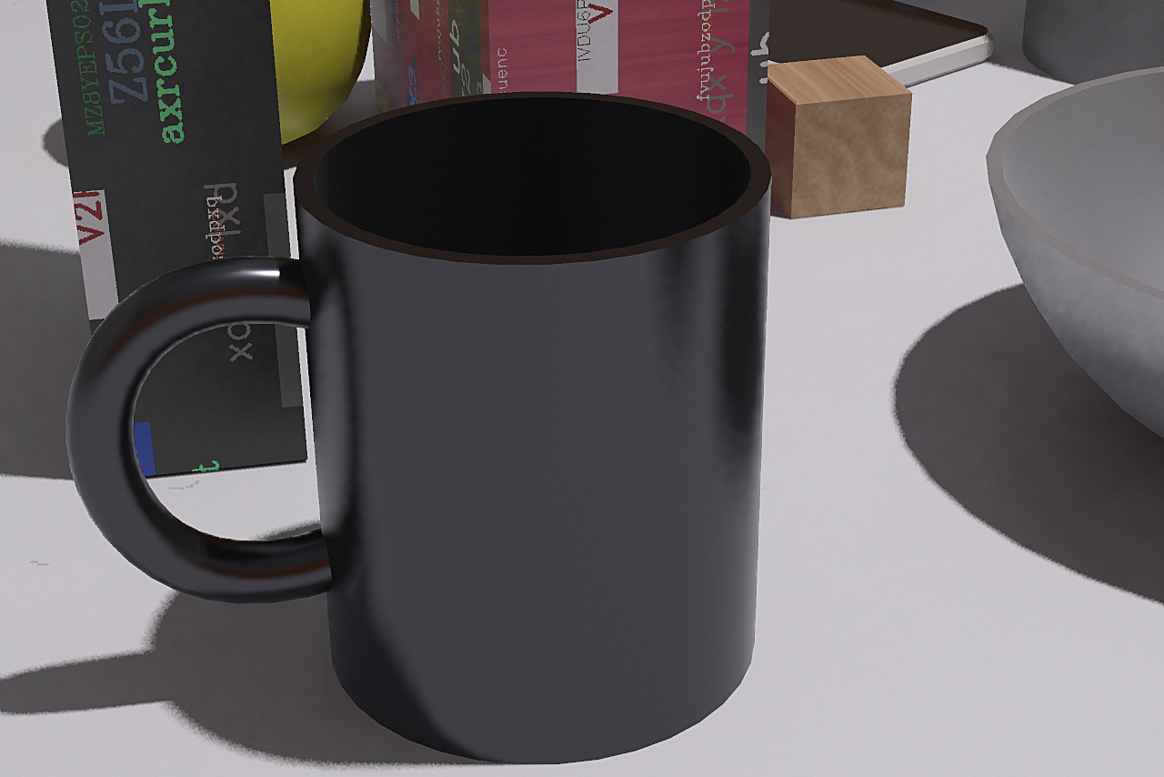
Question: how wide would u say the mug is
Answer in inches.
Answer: 4.1 in

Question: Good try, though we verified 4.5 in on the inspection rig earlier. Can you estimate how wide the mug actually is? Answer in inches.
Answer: 4.5 in

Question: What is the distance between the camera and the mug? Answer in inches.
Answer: 12 in

